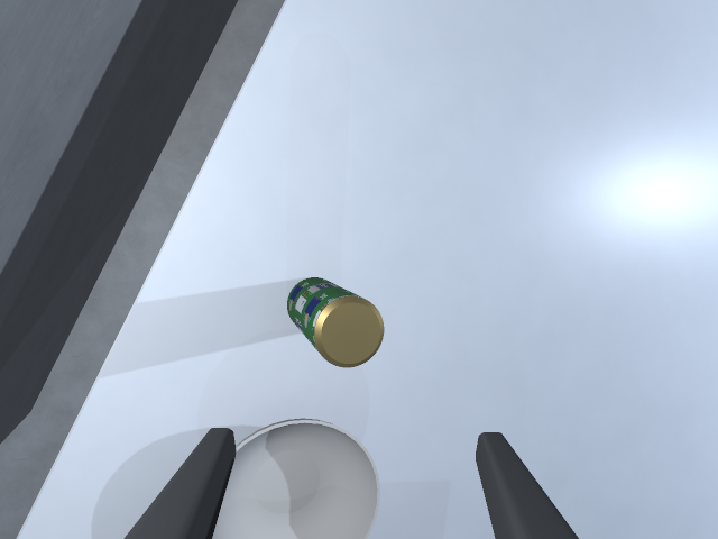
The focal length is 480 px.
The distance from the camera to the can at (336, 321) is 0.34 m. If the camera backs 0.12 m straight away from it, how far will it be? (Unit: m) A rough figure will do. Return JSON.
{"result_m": 0.46}
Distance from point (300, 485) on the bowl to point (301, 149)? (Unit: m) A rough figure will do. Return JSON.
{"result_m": 0.33}
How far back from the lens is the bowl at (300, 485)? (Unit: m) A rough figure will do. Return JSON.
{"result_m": 0.48}
